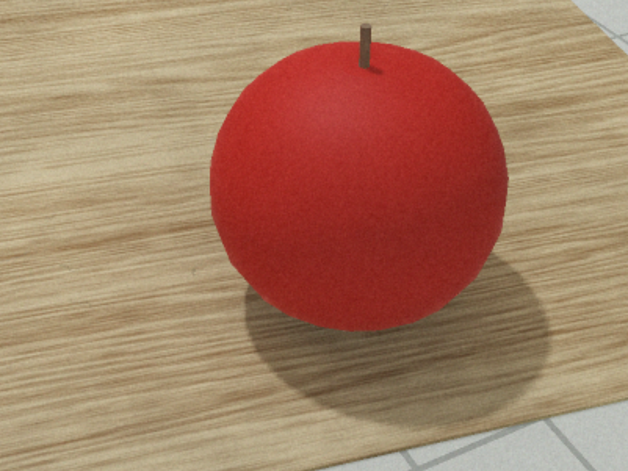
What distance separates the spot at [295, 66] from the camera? That's 252 mm.
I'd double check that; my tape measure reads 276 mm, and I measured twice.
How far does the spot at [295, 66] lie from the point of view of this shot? 276 mm.
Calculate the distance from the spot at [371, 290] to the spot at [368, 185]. I get 27 mm.
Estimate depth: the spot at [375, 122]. The depth is 258 mm.
